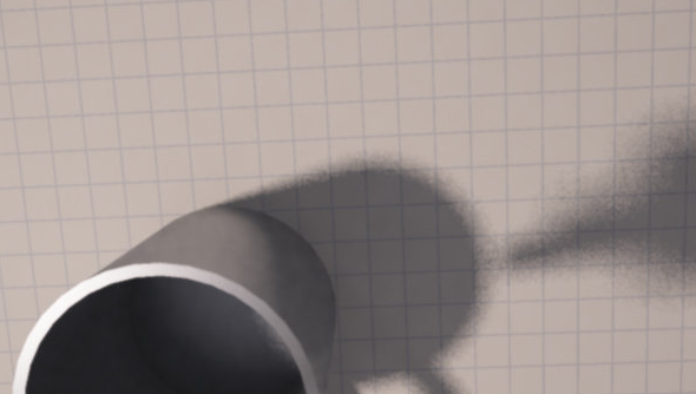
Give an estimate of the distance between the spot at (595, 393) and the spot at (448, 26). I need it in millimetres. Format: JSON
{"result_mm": 143}

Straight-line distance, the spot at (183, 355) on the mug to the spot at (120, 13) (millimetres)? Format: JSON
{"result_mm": 123}

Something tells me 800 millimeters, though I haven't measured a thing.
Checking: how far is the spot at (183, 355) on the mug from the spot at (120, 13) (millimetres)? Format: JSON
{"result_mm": 123}

